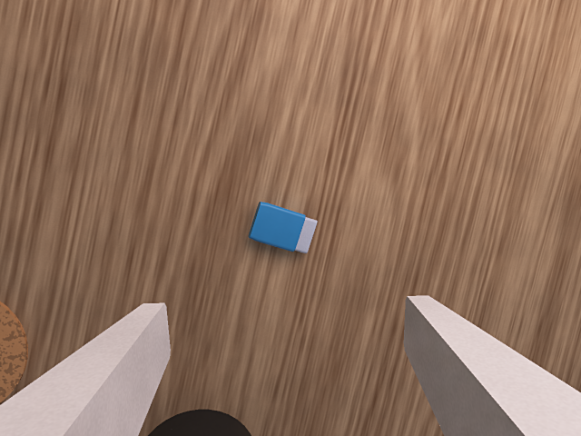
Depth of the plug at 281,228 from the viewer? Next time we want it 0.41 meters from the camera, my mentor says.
About 0.344 meters.

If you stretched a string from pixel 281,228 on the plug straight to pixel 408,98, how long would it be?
Estimated: 0.158 meters.

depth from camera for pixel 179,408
It's 0.353 meters away.

